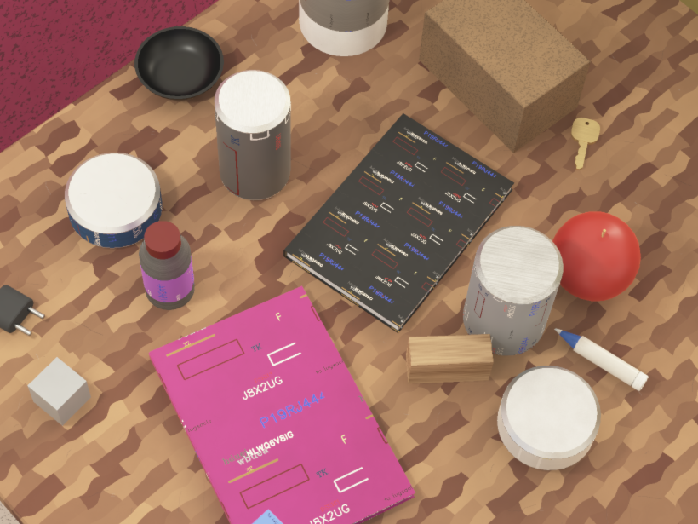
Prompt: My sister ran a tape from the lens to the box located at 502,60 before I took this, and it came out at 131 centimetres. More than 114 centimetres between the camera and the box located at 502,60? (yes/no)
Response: yes

